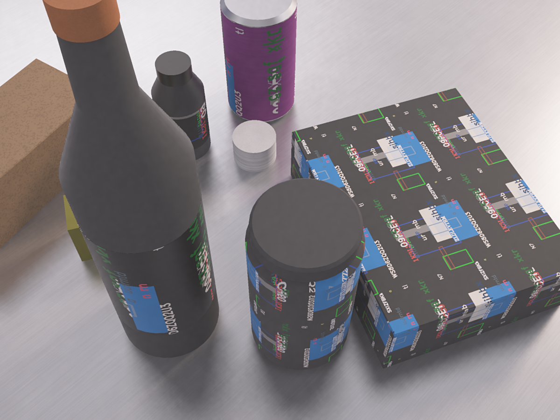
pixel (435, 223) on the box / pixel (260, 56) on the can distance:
21 centimeters
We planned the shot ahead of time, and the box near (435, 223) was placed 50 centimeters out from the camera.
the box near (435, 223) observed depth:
50 centimeters
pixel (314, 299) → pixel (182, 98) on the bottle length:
24 centimeters
